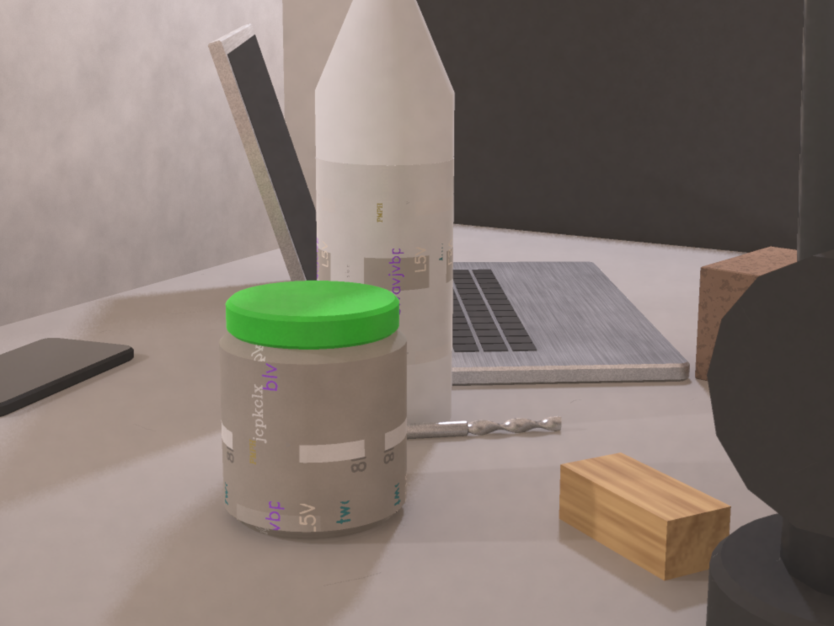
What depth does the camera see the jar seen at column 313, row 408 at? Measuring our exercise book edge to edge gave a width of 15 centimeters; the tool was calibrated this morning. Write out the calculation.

Real size ≈ 8.3 cm
Edges: (221, 409), (406, 409)
Size in the image = 406 - 221 = 185 px
Focal length ≈ 1380 px
Depth = focal length · real size / size in the image = 1380 · 8.3 / 185 = 61.9 cm
